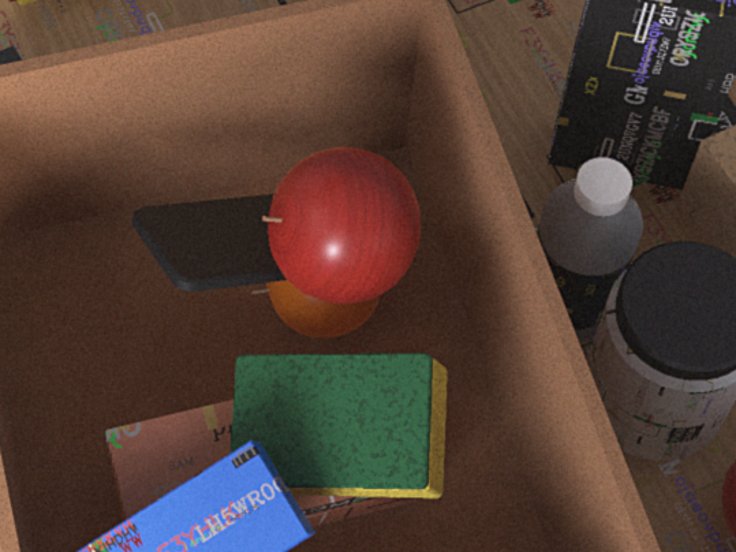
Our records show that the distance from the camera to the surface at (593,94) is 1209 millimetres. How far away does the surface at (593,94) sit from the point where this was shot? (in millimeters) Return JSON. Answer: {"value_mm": 1209}
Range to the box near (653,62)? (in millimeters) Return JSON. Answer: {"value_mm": 1165}
